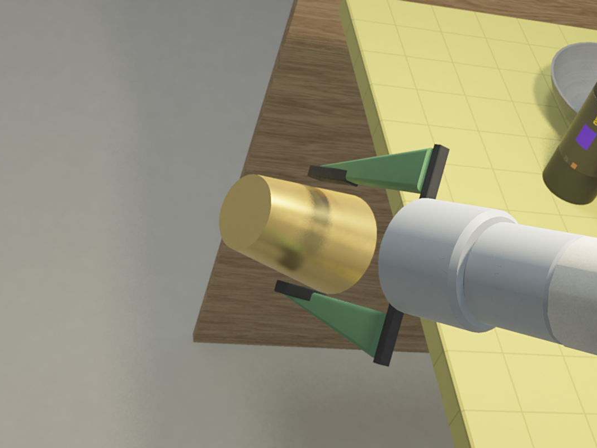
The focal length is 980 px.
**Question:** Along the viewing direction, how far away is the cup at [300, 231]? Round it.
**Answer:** about 25 inches

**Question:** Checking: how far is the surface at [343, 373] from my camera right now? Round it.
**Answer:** about 76 inches

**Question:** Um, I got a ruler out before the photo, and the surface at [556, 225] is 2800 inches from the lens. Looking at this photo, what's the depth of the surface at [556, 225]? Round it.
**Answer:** 2800 inches can't be right. It looks like about 38 inches.

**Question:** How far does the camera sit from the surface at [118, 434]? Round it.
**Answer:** about 67 inches

